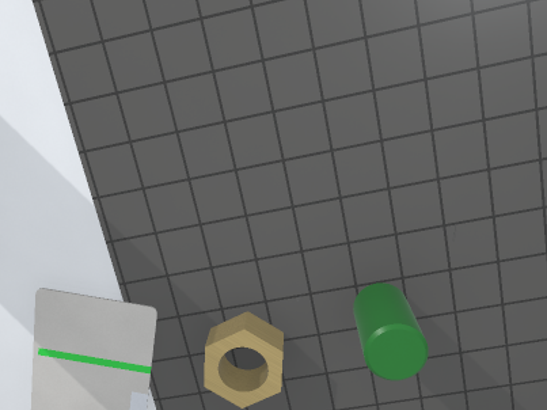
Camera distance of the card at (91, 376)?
245 millimetres.
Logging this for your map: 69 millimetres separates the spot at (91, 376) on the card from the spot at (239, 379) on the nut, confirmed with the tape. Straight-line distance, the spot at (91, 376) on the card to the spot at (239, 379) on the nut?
69 millimetres.
